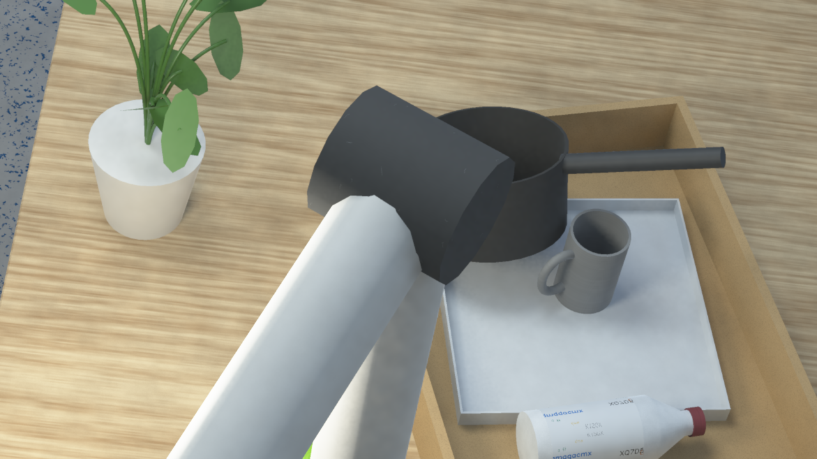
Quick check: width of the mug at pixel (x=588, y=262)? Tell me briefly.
roughly 0.07 metres
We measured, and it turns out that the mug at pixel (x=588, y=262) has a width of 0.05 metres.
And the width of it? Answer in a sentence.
No need to estimate: it's 0.05 metres.
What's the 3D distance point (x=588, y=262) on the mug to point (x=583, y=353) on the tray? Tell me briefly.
0.08 metres
